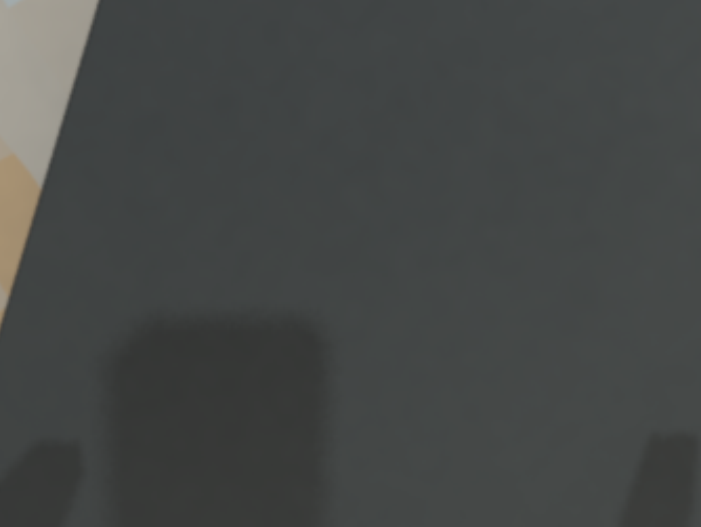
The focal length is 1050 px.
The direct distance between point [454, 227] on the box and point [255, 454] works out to 5.9 centimeters.
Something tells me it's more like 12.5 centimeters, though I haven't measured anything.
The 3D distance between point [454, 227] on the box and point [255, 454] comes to 5.9 centimeters.
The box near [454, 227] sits 18.7 centimeters from the camera.
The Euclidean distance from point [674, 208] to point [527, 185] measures 2.7 centimeters.
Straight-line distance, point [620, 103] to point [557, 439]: 6.5 centimeters.
